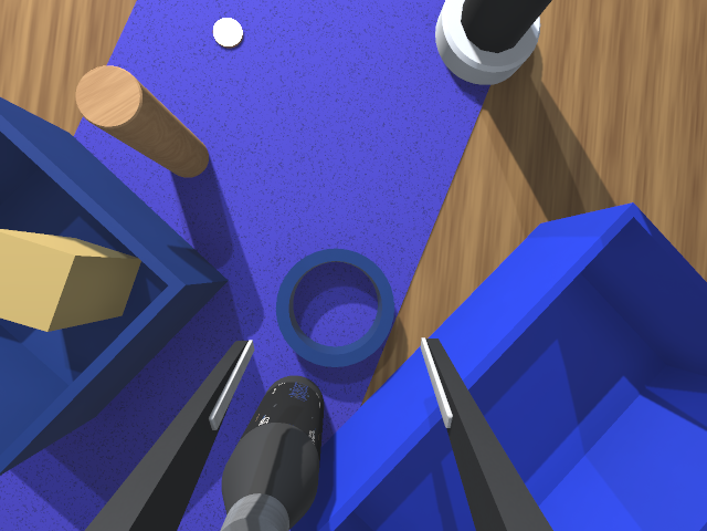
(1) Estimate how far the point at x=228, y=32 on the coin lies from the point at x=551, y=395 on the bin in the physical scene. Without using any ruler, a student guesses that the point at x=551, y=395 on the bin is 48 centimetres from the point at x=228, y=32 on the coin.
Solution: 43.9 centimetres
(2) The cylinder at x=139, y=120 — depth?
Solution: 16.7 centimetres
